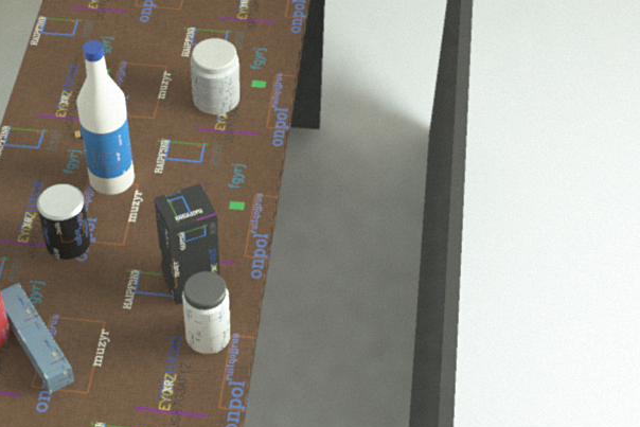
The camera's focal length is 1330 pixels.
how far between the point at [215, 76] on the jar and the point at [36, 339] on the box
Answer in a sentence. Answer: It's about 0.57 m.
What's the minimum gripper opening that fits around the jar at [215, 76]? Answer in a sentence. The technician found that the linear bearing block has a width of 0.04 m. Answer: My estimate is 0.08 m.
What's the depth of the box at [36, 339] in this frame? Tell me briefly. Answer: 2.02 m.
